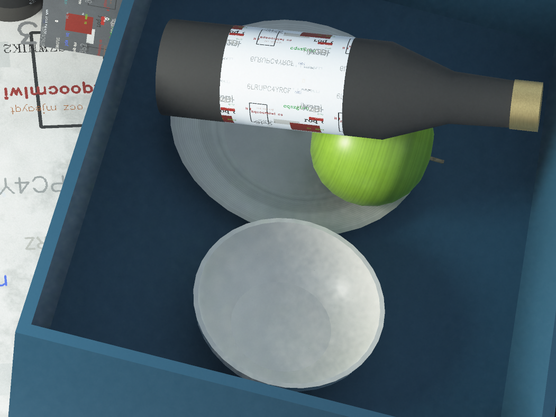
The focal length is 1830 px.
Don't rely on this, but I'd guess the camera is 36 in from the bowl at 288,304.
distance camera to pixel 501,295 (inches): 47
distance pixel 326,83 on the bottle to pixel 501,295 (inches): 8
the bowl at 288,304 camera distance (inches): 46
